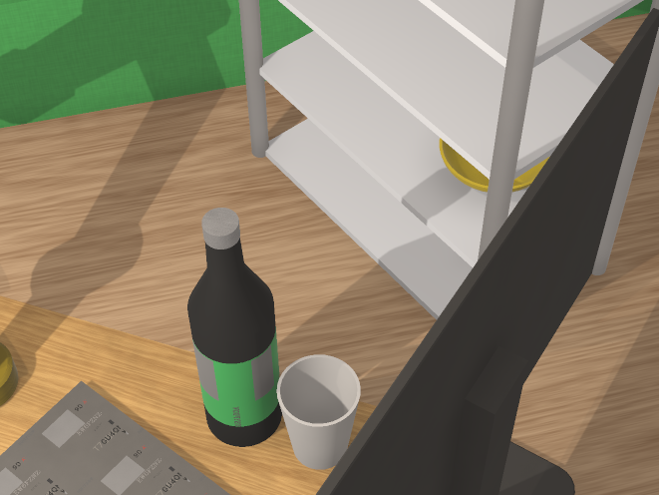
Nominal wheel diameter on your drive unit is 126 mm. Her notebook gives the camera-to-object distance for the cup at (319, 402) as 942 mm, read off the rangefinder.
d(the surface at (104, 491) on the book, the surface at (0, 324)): 194 mm
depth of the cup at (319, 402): 942 mm
